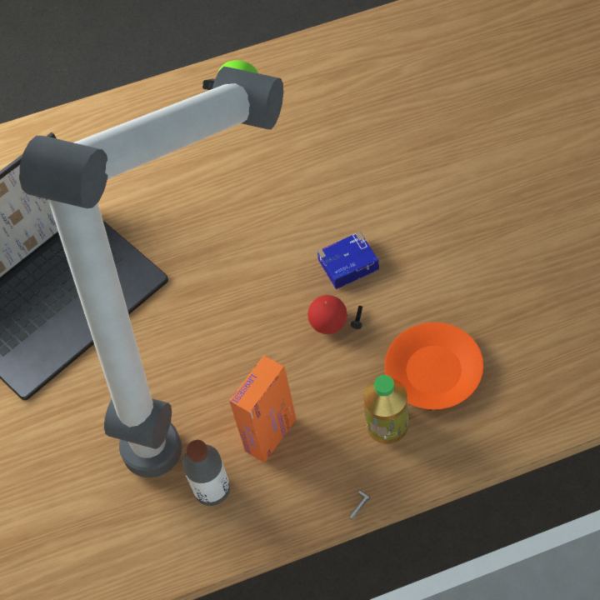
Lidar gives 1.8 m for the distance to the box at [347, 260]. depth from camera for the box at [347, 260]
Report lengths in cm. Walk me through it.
Depth = 180.0 cm (given)
There's nothing to calculate: the depth is 180.0 cm.
